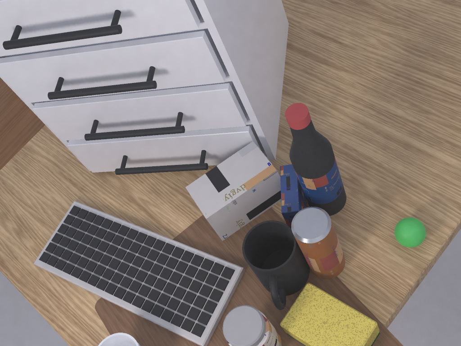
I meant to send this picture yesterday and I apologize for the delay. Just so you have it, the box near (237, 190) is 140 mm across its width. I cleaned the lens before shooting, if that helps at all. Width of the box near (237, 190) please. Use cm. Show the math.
Actual size = 14.0 cm, as given
There's nothing to calculate: the width is 14.0 cm.
